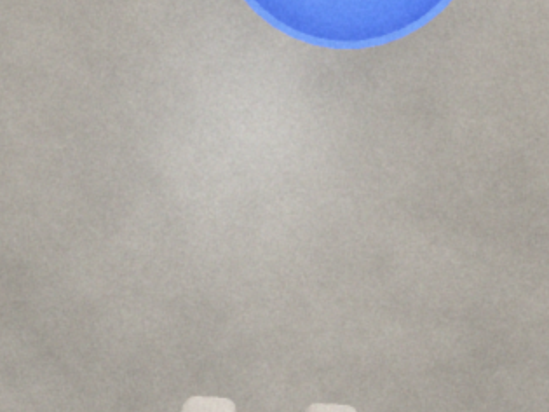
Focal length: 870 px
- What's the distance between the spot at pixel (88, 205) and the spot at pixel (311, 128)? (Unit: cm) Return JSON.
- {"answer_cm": 10.5}
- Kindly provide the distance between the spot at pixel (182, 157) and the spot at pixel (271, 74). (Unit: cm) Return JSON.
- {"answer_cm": 5.4}
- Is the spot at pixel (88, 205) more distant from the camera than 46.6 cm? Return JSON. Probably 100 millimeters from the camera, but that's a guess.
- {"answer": false}
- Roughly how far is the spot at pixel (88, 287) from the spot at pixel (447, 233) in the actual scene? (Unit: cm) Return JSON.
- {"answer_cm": 16.5}
